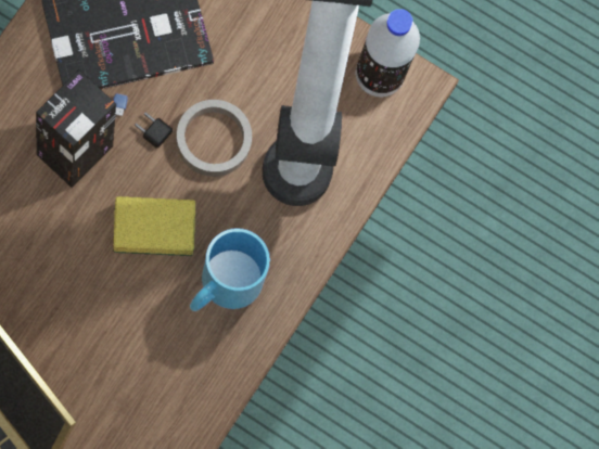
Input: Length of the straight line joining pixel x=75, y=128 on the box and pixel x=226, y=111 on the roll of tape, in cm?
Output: 27
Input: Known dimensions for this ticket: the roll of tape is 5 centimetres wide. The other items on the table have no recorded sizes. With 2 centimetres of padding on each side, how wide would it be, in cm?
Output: 9
